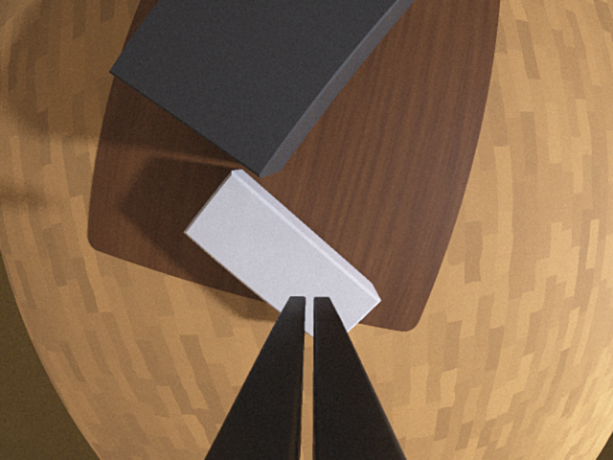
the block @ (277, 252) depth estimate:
156 mm
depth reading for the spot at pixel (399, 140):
171 mm
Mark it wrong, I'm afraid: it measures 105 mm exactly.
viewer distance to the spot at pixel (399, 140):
105 mm
